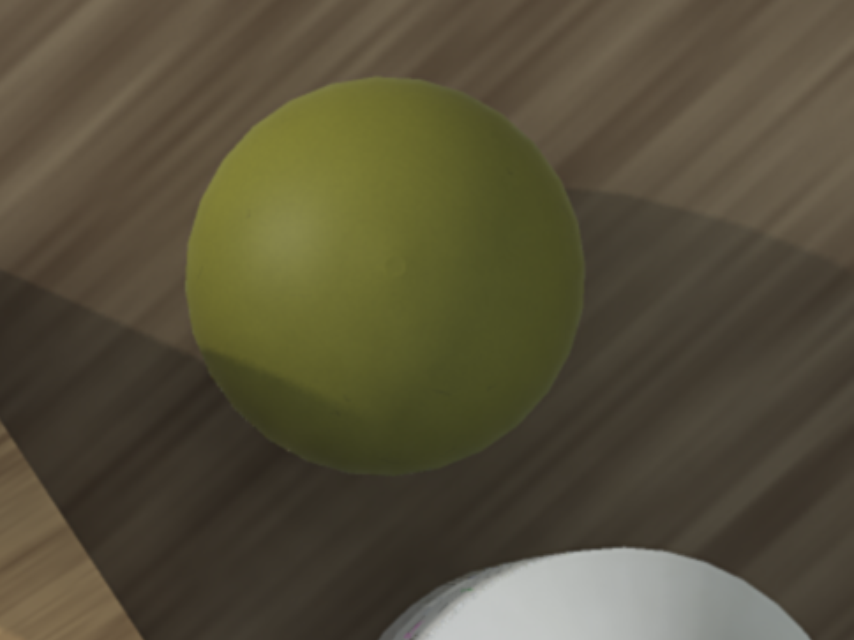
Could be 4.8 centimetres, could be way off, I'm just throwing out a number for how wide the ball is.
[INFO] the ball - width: 5.6 centimetres
